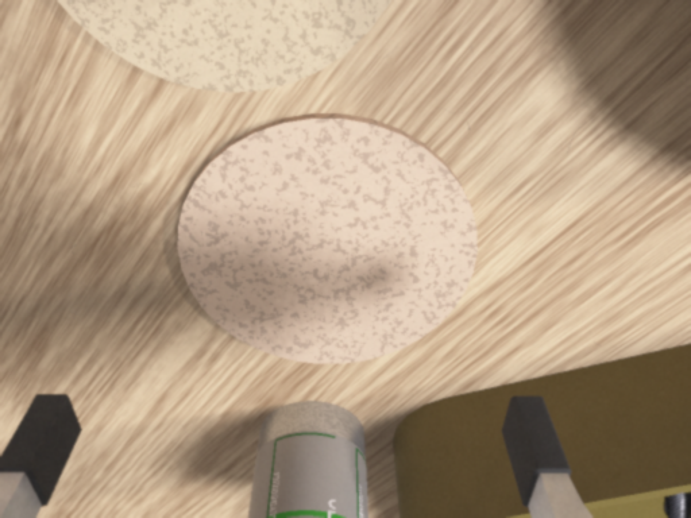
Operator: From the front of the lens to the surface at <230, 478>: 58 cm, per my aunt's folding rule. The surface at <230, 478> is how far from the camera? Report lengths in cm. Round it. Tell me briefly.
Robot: Depth: 58 cm.
